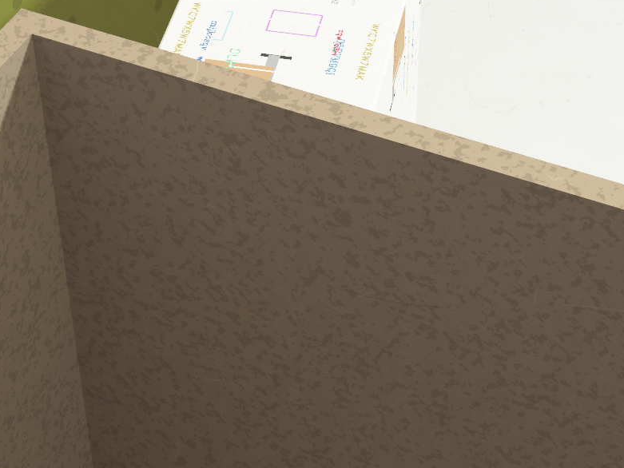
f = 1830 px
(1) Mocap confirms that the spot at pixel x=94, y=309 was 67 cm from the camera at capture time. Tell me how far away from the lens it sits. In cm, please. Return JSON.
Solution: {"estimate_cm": 67}
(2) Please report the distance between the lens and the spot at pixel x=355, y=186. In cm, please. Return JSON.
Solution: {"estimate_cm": 56.8}
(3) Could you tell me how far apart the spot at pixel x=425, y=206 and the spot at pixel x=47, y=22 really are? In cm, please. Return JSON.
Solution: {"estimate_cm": 13.8}
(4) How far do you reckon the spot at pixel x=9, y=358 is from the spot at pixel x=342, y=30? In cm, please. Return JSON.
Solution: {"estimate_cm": 16.5}
